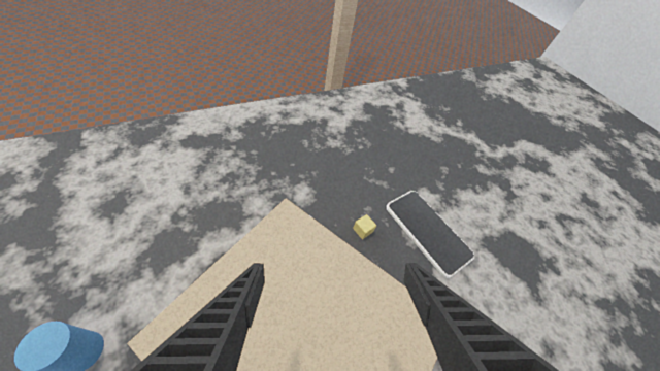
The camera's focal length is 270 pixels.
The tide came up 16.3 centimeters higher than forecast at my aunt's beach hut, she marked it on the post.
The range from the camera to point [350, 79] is 229.1 centimeters.
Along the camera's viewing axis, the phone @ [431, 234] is 43.5 centimeters out.
